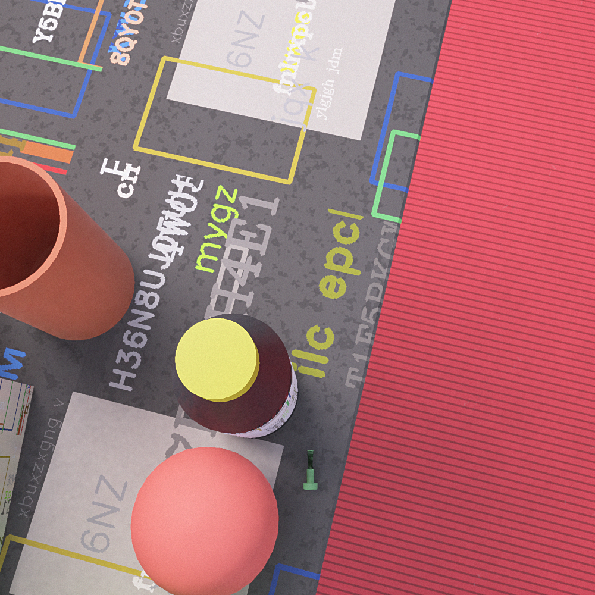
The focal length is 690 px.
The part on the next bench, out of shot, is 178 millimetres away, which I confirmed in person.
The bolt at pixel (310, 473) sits 374 millimetres from the camera.
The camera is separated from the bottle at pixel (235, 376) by 252 millimetres.
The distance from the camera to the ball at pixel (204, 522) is 307 millimetres.
